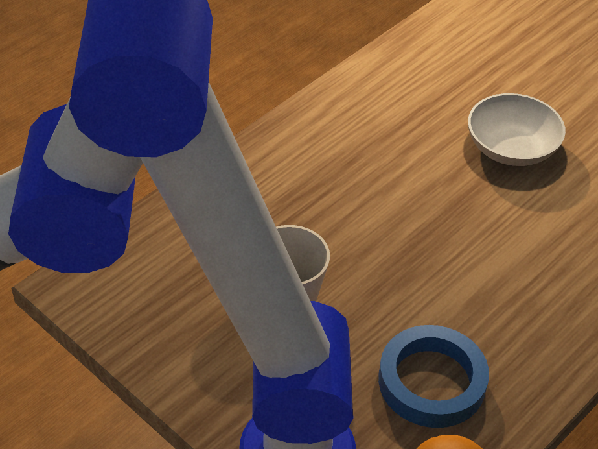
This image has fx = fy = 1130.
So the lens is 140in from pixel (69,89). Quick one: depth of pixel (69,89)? 140in
